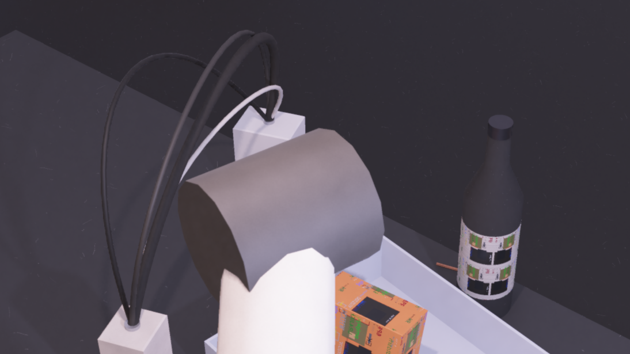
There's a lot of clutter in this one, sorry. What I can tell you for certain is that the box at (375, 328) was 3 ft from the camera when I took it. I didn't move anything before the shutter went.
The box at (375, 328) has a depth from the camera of 3 ft.
